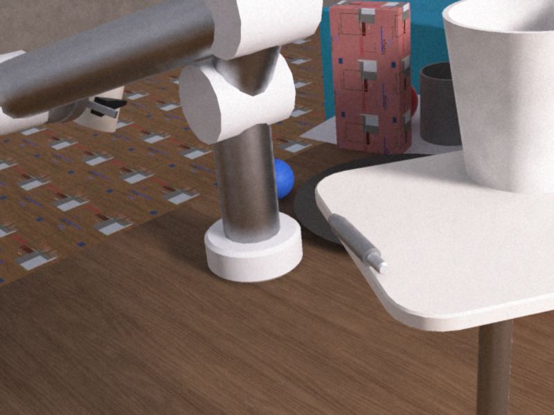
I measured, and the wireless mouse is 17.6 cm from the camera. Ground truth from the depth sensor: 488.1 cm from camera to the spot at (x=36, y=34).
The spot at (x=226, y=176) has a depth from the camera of 85.2 cm.
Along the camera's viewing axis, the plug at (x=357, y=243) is 38.7 cm out.
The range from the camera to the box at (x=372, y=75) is 112.8 cm.
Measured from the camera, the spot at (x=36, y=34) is 488.1 cm away.
